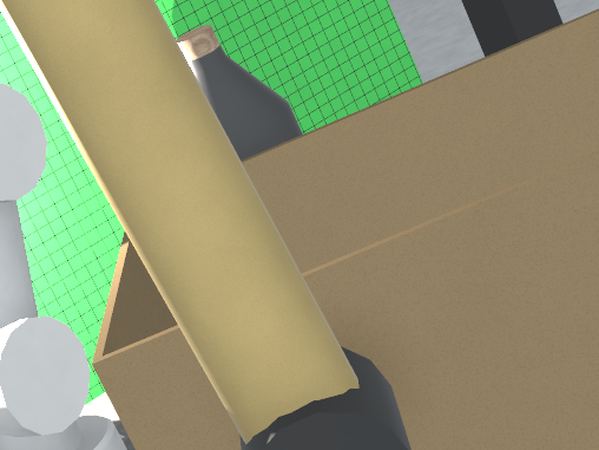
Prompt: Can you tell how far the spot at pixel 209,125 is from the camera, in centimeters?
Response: 97.2 cm.

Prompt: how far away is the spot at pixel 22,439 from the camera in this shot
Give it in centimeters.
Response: 150.4 cm from the camera.

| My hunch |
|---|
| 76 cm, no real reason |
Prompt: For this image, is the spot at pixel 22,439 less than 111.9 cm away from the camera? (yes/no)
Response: no

